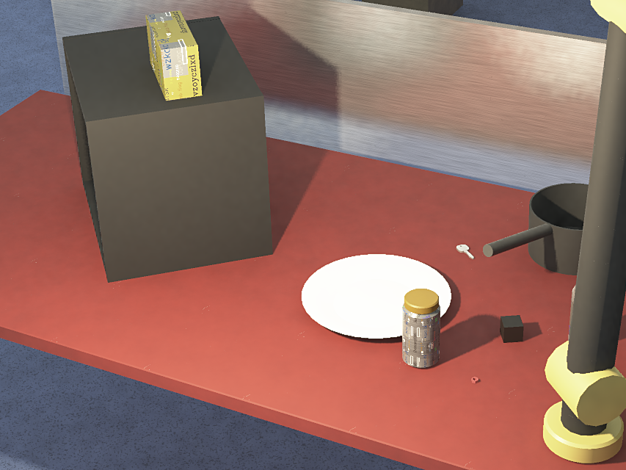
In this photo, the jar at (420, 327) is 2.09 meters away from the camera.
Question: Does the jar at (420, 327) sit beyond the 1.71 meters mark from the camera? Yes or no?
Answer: Yes.

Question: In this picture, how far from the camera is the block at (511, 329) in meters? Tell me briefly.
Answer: Relative to the camera, the block at (511, 329) sits at a depth of 2.18 meters.

